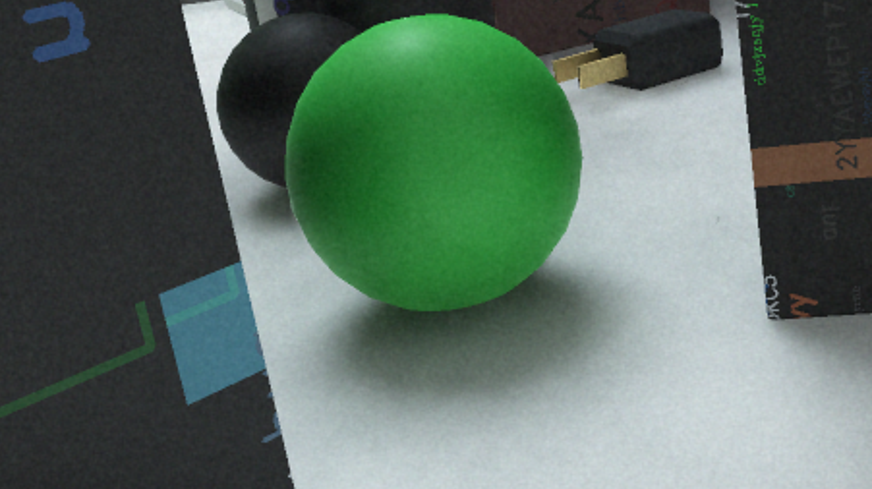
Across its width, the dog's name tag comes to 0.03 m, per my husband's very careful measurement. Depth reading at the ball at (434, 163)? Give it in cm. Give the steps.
Physical size ~ 5.0 cm
Opposite edges: (329, 58), (538, 268)
Size in pixels = sqrt((538 - 329)**2 + (268 - 58)**2) = 296 px
Focal length ~ 1260 px
Distance from the camera = focal length * physical size / size in pixels = 1260 * 5.0 / 296 = 21.3 cm
